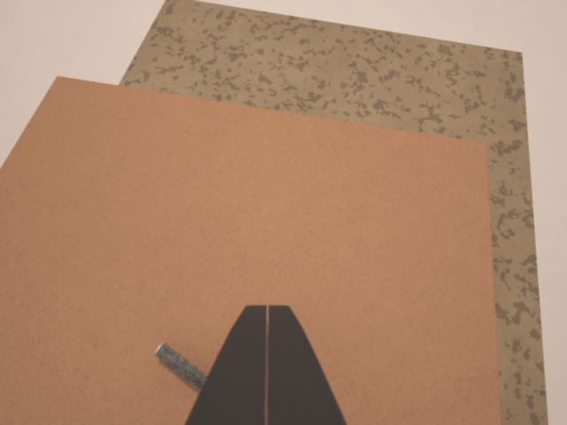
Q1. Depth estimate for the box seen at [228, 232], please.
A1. 155 millimetres

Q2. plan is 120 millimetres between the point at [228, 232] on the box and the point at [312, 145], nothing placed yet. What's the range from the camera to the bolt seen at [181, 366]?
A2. 126 millimetres

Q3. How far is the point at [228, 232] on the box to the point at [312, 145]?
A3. 61 millimetres

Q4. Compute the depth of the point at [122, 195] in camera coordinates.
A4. 163 millimetres

